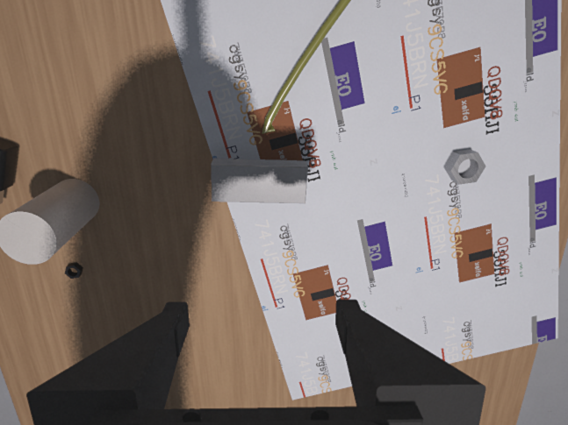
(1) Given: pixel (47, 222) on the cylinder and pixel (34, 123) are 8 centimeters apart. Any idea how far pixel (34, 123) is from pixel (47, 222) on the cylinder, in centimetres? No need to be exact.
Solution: 8 centimeters
